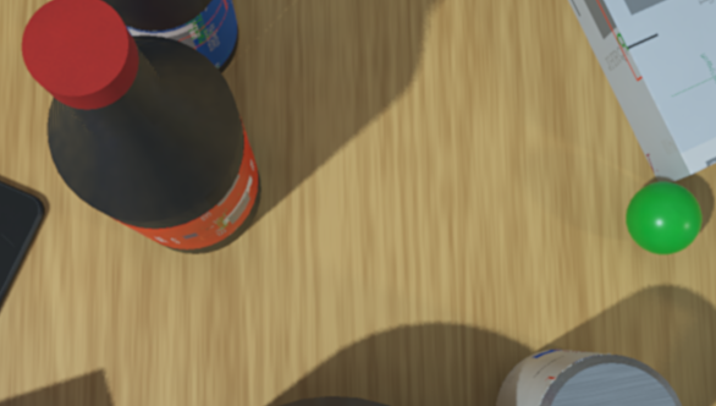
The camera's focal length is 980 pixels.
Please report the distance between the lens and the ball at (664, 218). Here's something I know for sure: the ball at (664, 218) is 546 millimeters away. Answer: 546 millimeters.
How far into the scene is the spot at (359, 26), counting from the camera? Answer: 594 millimeters.
